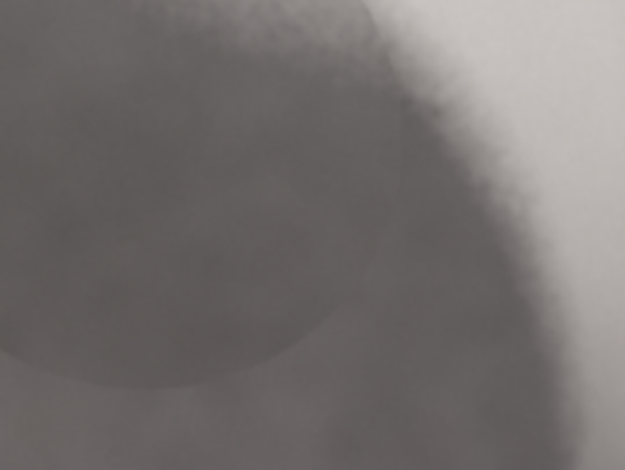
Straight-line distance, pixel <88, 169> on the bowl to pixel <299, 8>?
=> Approx. 35 millimeters.
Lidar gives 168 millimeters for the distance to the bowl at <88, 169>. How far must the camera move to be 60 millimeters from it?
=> 108 millimeters.
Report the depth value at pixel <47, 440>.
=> Approx. 174 millimeters.
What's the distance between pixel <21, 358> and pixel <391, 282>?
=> Approx. 49 millimeters.
